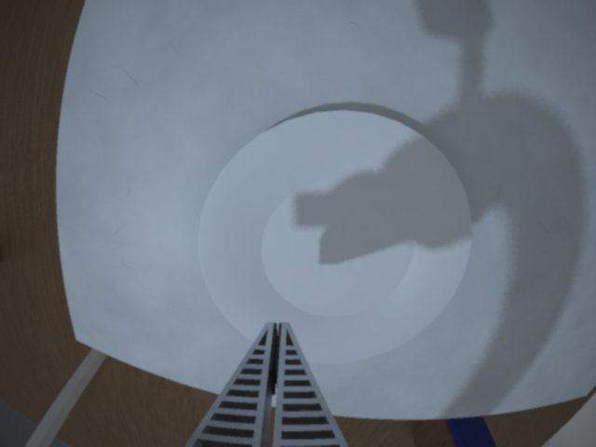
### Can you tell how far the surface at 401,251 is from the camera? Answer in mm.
177 millimeters

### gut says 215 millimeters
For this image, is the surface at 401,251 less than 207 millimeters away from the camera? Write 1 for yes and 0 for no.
1

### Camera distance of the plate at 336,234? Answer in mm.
174 millimeters

